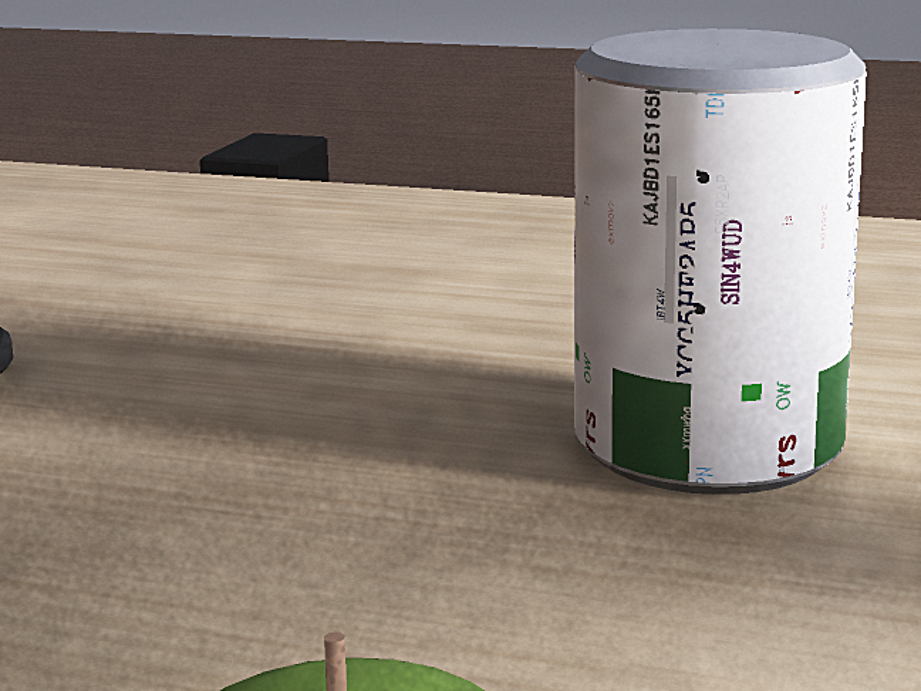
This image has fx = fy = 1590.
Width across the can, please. around 2.8 inches
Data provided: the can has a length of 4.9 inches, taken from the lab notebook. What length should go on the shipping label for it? 4.9 inches
